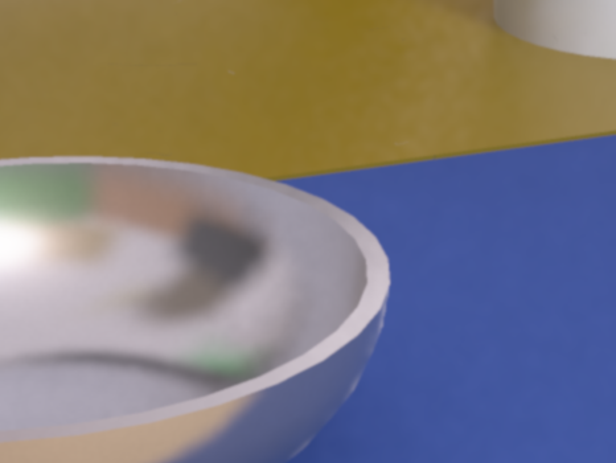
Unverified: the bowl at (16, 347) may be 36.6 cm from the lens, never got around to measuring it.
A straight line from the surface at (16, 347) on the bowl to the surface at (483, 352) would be 7.3 cm long.
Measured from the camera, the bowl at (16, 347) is 32 cm away.
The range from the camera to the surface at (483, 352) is 32.9 cm.
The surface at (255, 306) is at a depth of 31.3 cm.
